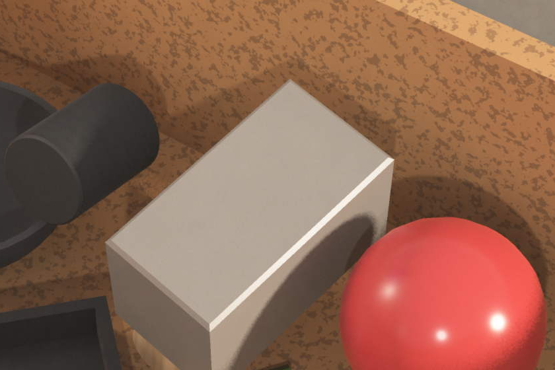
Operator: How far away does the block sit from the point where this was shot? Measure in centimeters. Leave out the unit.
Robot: 57.8
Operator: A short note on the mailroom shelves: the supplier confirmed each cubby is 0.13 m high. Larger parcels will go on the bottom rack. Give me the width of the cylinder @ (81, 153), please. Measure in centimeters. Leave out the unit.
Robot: 3.4
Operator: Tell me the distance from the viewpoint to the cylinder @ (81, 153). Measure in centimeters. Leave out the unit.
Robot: 62.1
